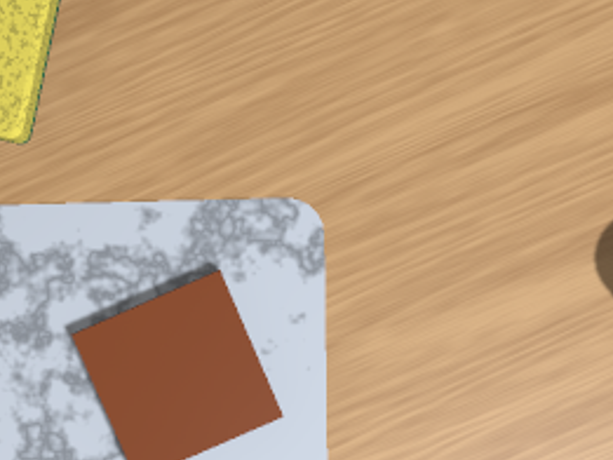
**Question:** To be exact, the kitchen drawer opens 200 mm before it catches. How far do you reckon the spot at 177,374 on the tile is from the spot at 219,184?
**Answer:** 64 mm

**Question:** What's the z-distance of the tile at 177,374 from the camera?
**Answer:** 374 mm

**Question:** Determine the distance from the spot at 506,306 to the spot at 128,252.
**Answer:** 127 mm

